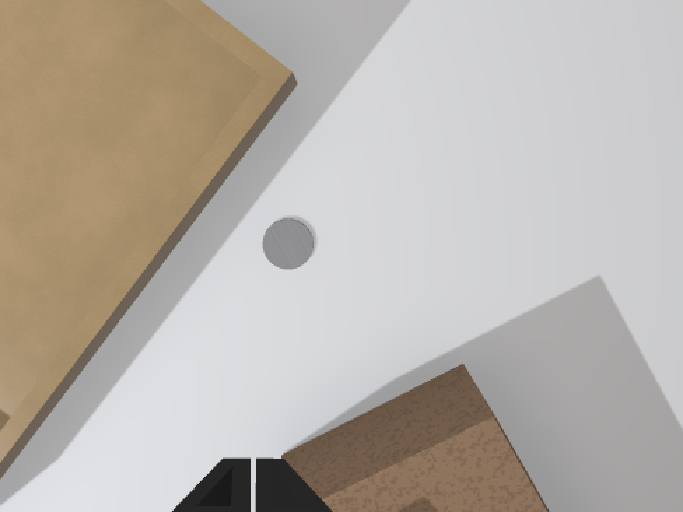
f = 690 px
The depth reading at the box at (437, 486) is 29.4 cm.
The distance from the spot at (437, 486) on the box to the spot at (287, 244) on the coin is 12.5 cm.
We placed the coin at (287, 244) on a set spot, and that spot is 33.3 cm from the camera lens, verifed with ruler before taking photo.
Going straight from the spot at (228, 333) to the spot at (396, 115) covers 13.3 cm.
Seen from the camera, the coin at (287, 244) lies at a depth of 33.3 cm.
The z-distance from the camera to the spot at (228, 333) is 34.3 cm.
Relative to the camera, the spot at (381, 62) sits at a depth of 32 cm.
